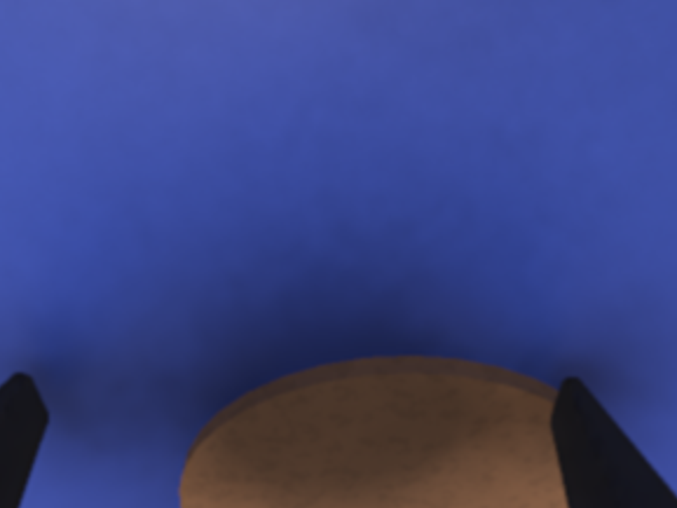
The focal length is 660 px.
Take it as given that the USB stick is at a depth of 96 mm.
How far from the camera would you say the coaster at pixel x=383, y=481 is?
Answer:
Roughly 145 mm.
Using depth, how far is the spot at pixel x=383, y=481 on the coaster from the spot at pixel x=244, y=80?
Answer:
Around 95 mm, point to point.
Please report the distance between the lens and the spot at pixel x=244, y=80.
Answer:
86 mm.
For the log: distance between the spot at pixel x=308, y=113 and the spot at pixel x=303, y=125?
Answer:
It's about 2 mm.
